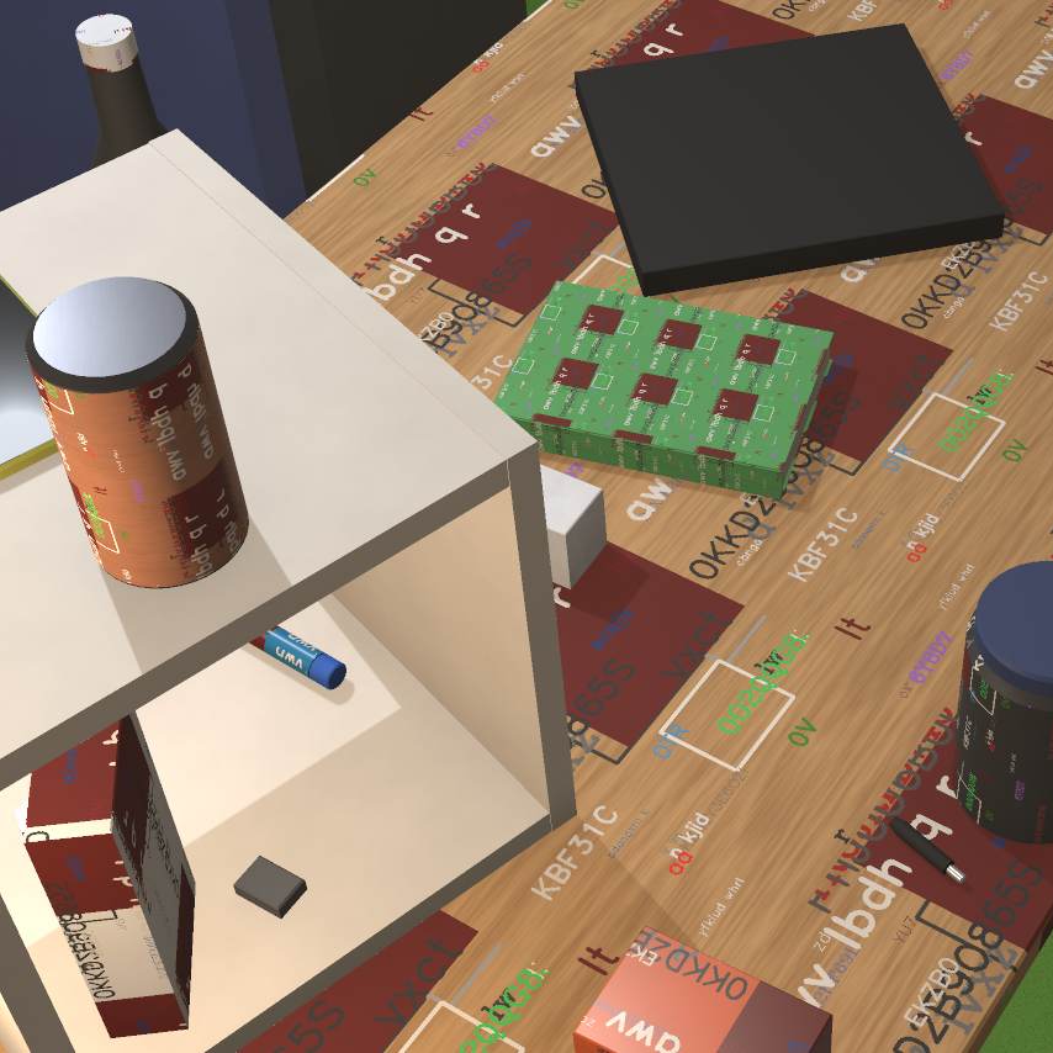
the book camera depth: 136 cm
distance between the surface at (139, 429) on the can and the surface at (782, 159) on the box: 78 cm
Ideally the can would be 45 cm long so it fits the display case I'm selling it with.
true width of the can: 6 cm
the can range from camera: 82 cm
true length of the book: 20 cm
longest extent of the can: 13 cm
